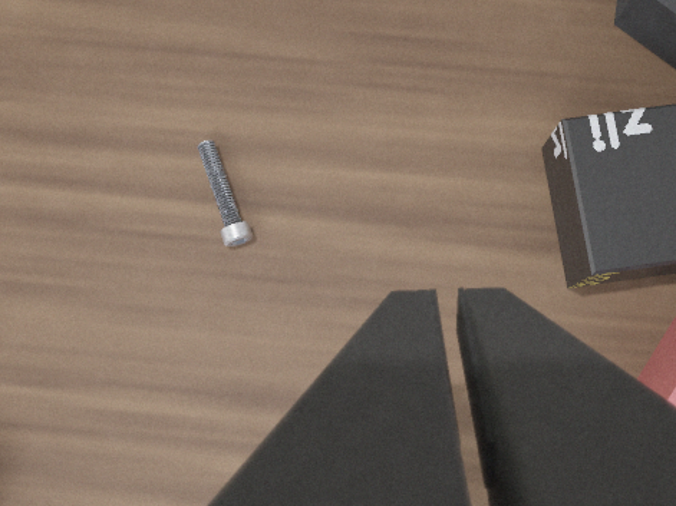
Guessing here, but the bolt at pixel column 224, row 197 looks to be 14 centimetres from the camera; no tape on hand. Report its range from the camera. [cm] Around 20.4 centimetres.
